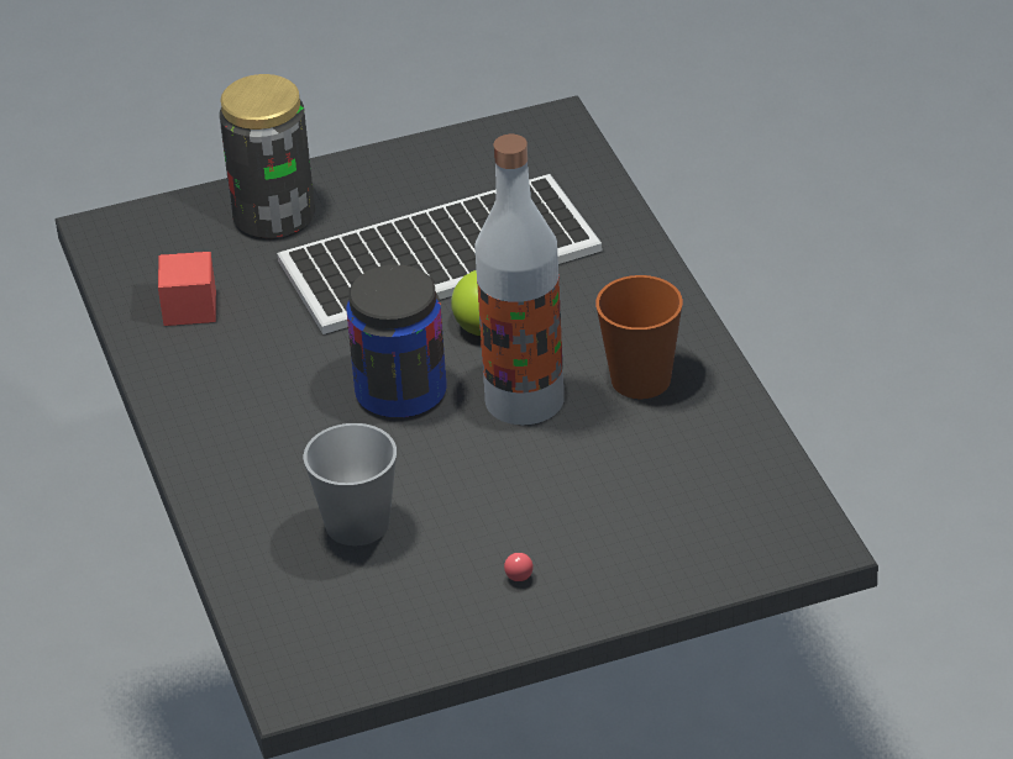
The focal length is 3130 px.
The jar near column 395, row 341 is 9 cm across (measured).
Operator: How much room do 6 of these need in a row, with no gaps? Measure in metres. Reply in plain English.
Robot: It works out to 0.54 meters.
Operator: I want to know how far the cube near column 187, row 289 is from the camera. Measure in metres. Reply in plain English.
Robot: The depth is 3.14 meters.
